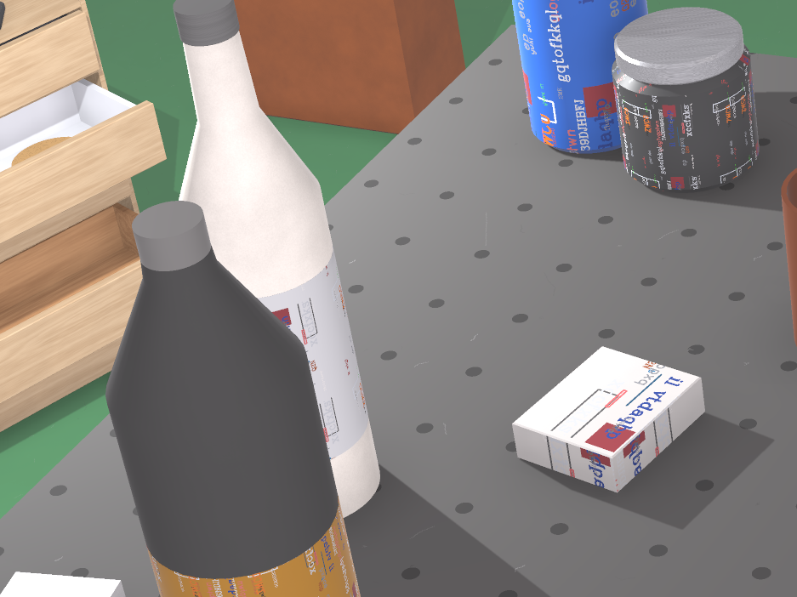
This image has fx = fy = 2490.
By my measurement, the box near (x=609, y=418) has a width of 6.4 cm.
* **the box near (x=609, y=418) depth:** 97.7 cm
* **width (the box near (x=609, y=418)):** 6.4 cm
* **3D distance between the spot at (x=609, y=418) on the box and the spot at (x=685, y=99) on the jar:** 20 cm
